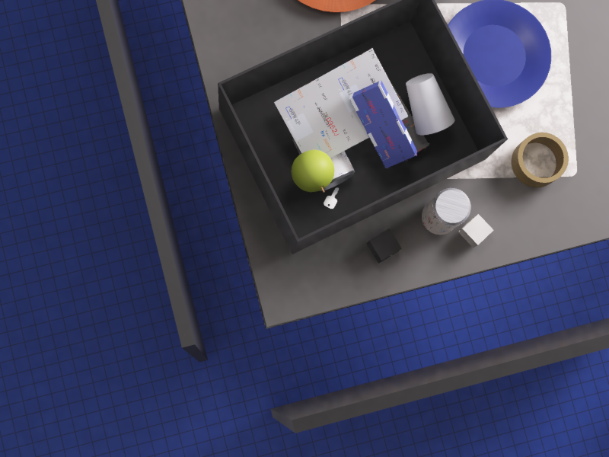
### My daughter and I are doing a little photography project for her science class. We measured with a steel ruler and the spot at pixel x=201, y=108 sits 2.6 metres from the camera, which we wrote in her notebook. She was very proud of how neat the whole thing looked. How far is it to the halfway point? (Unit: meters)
1.3 metres

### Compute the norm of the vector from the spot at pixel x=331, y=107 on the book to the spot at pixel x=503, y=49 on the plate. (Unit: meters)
0.38 metres

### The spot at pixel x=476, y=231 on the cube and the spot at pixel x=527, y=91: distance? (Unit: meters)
0.29 metres

